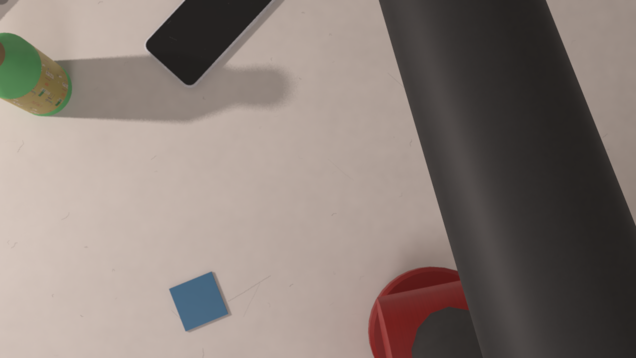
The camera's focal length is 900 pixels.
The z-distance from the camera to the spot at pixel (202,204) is 91.8 cm.
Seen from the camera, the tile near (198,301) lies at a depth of 90.6 cm.
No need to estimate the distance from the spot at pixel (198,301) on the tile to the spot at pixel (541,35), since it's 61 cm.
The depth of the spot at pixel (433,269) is 90.6 cm.
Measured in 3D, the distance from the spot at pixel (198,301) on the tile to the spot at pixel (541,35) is 61 cm.
